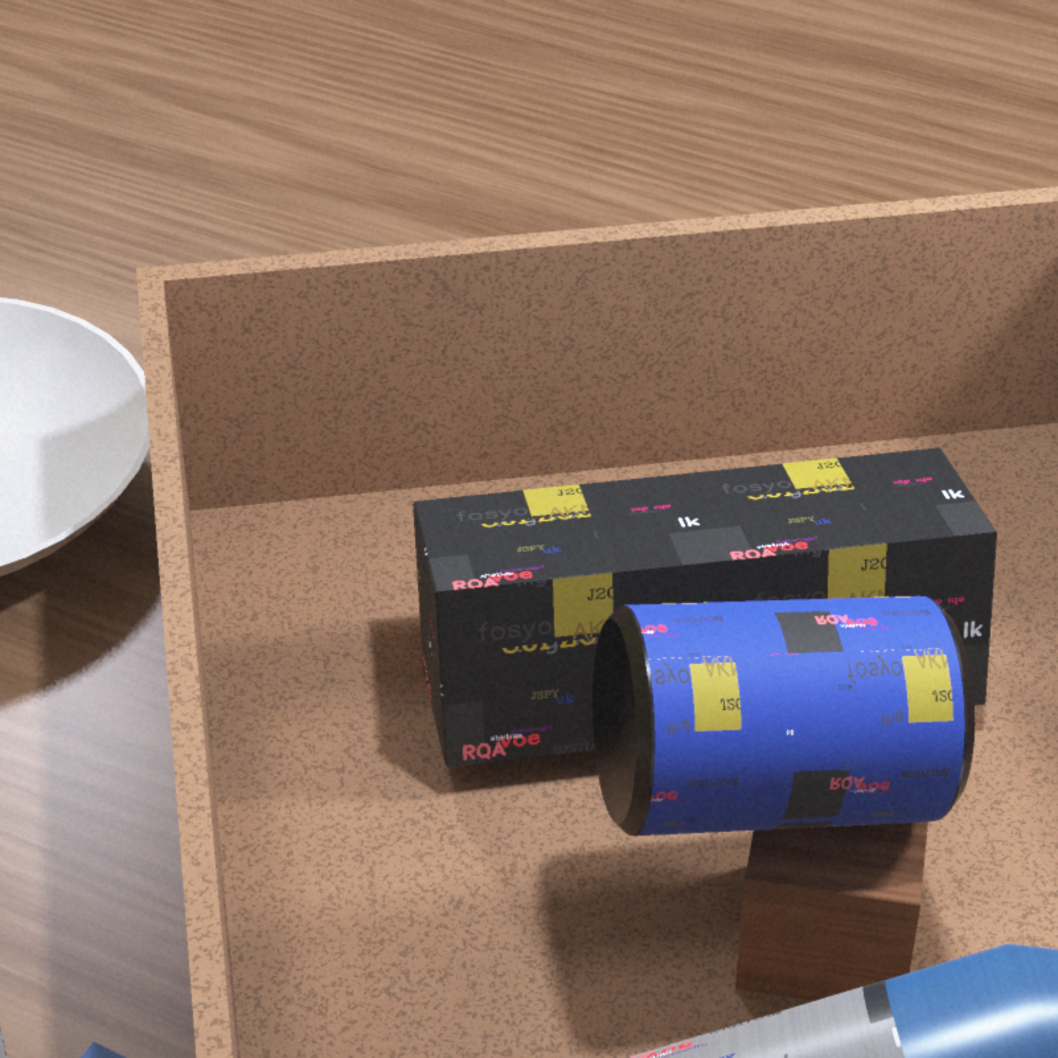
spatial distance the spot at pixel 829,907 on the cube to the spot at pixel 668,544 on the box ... 15.2cm
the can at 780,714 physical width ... 7.2cm
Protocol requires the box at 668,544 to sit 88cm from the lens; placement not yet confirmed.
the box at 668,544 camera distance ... 89.8cm
